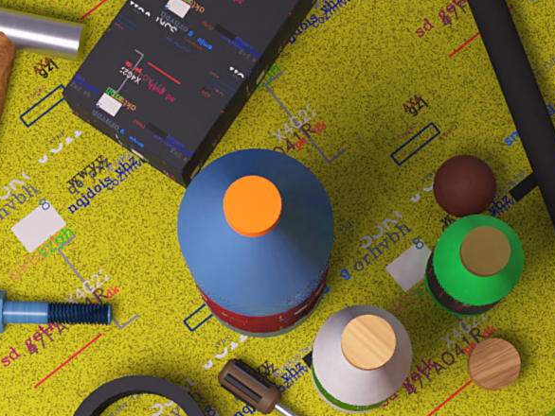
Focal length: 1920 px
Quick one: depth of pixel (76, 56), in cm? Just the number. 131
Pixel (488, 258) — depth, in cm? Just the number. 117
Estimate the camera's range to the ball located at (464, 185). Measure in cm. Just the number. 127
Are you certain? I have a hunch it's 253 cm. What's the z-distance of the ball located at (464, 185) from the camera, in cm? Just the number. 127
